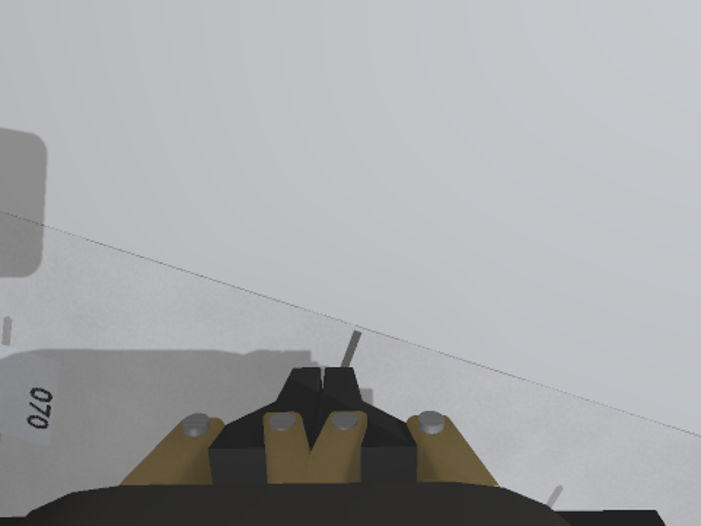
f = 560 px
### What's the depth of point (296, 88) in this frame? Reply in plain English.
The camera sees point (296, 88) at a depth of 11.4 cm.

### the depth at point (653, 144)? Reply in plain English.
The camera sees point (653, 144) at a depth of 11.3 cm.

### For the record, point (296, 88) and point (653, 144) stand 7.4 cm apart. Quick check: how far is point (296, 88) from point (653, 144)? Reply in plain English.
Between point (296, 88) and point (653, 144), the distance is 7.4 cm.

